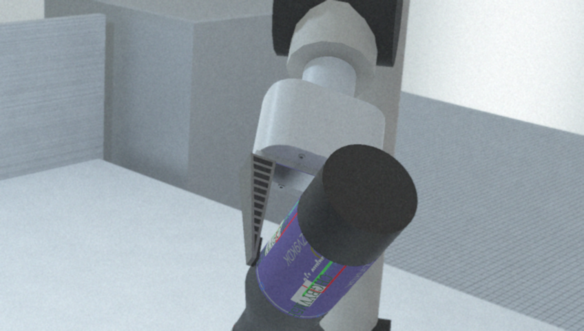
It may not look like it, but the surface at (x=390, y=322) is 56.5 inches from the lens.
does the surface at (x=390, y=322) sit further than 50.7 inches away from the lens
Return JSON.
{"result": true}

